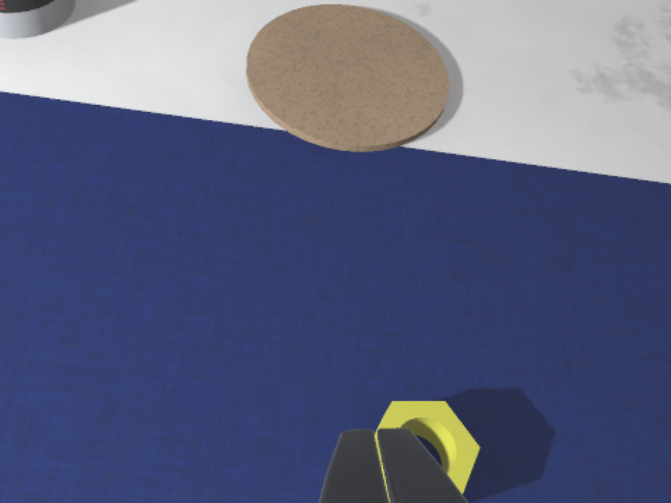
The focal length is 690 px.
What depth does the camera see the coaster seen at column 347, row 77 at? around 34 centimetres
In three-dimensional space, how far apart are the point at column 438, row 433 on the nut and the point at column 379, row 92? around 17.1 centimetres
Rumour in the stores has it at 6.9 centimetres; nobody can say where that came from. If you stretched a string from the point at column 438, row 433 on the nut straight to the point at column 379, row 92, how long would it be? around 17.1 centimetres
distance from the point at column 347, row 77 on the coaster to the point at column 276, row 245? around 10.4 centimetres
